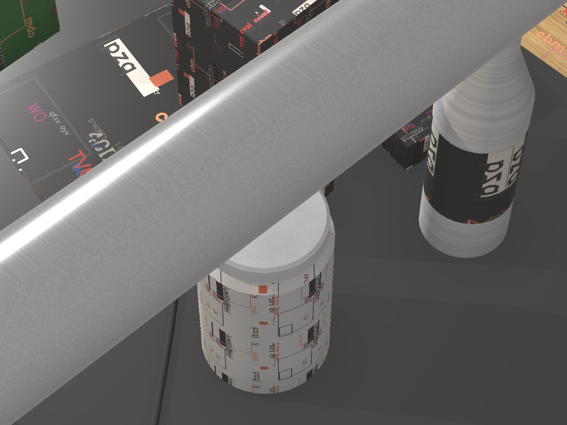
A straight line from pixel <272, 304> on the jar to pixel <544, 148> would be 0.295 m long.
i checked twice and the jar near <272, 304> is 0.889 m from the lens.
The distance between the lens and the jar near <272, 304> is 0.889 m.
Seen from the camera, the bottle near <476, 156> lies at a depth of 0.95 m.
